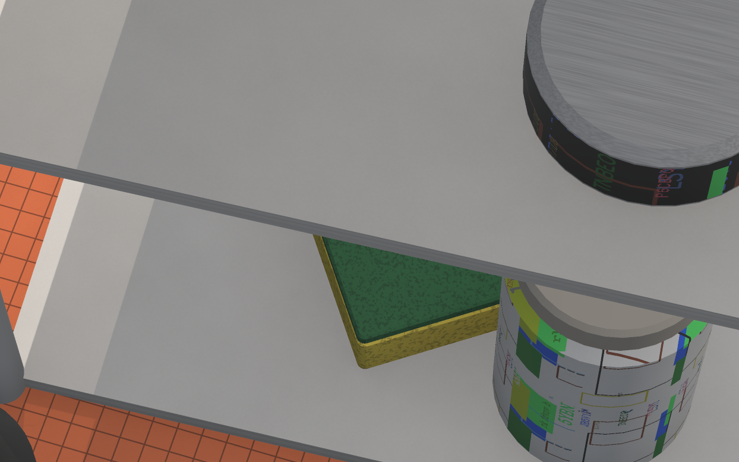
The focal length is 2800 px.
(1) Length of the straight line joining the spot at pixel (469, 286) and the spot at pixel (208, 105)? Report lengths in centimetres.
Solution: Around 18.6 centimeters.
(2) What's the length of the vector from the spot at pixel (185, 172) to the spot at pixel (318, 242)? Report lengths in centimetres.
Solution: Around 19.7 centimeters.
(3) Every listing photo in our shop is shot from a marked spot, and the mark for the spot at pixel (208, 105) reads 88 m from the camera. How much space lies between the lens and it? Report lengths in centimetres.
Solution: That 88 m doesn't fit this picture. I'd estimate 88 centimeters.
